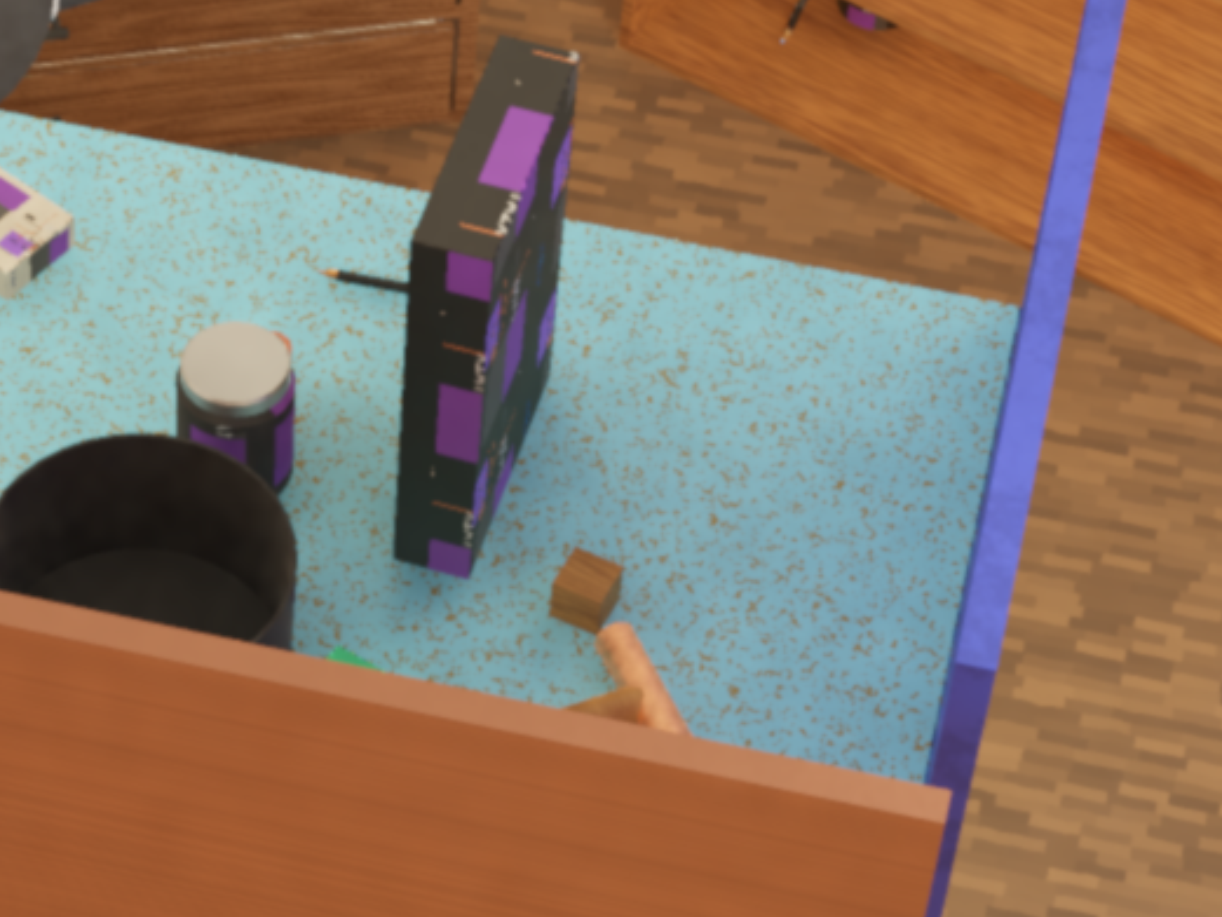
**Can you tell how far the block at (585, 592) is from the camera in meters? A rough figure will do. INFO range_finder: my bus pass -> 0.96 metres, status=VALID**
Close to 3 metres.

